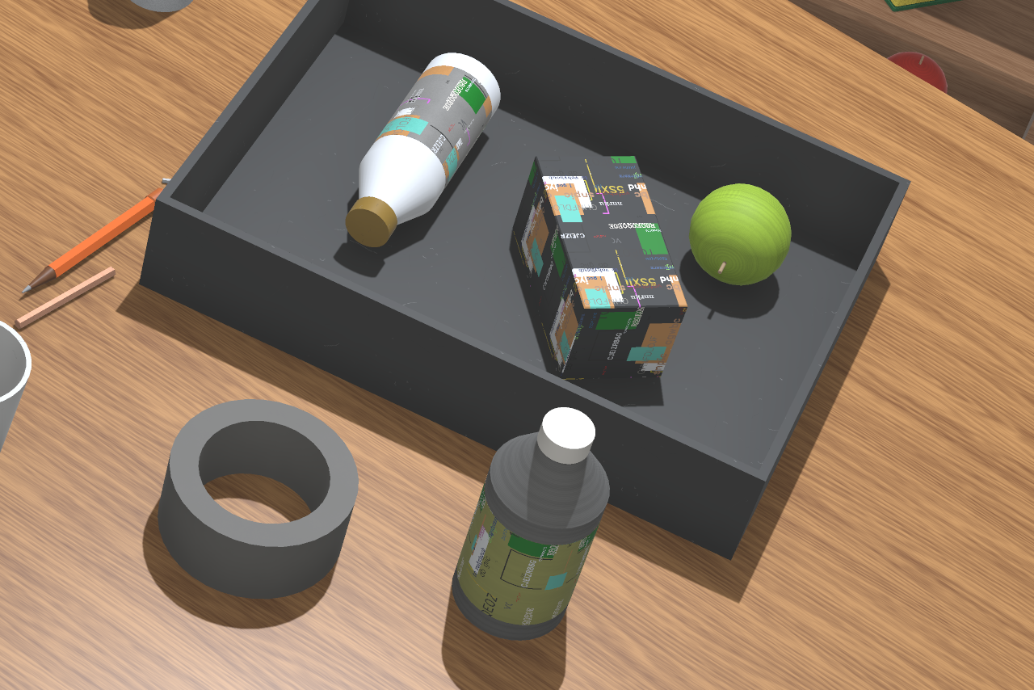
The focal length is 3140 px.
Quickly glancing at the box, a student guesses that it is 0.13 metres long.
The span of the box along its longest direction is 0.15 metres.
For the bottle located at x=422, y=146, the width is 0.05 metres.
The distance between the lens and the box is 1.93 metres.
